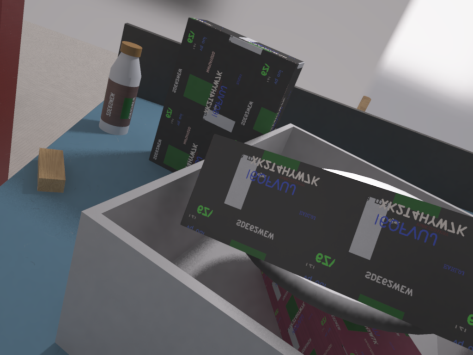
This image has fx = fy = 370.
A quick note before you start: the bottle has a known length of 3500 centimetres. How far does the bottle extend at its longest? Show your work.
3500 centimetres can't be right, so I'll go by the picture.
Distance from the camera ≈ 56.7 cm
Opposite edges: (112, 134), (132, 42)
Size in pixels = √((132 − 112)² + (134 − 42)²) = 94 px
True size = distance from the camera × size in pixels ÷ focal length = 56.7 × 94 ÷ 370 = 14.4 cm
